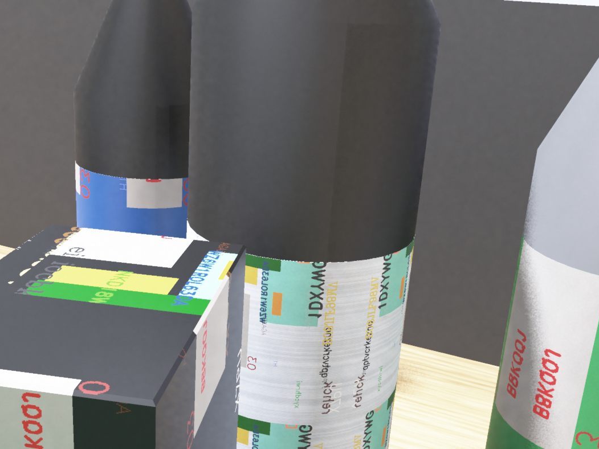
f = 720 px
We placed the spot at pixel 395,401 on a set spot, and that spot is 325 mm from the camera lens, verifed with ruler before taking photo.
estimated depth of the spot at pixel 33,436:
94 mm
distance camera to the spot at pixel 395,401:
325 mm
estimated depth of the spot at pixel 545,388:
204 mm
